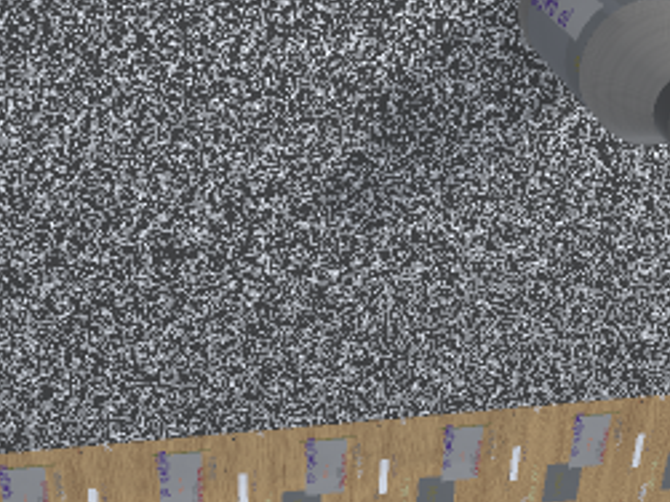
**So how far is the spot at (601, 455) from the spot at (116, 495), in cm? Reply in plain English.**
That's roughly 66.5 cm.

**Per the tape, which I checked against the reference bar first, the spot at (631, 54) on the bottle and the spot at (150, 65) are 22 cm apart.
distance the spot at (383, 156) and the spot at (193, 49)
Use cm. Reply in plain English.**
10.7 cm

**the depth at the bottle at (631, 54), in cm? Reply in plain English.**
Depth: 40.4 cm.

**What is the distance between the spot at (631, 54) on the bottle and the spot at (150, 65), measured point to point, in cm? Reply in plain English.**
I get 22 cm.

